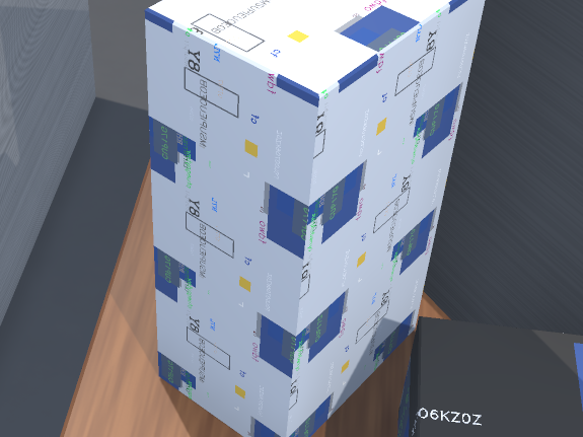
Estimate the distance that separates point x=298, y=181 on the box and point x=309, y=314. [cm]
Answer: 5.9 cm
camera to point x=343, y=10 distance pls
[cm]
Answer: 30.4 cm
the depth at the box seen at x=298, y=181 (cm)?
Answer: 29.4 cm
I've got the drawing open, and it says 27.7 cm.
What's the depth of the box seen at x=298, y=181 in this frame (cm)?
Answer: 27.7 cm
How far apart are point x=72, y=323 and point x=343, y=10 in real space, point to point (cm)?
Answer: 112.3 cm
